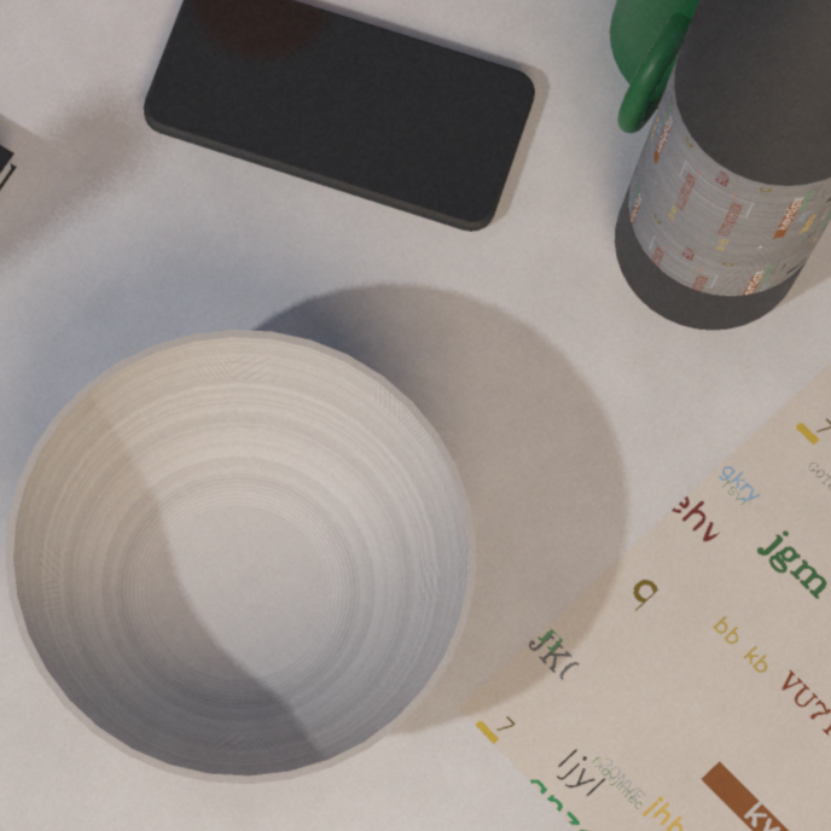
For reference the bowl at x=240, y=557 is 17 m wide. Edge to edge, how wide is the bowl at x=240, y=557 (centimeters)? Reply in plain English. About 17.4 cm, going by the photo. Is 17 m a typo?
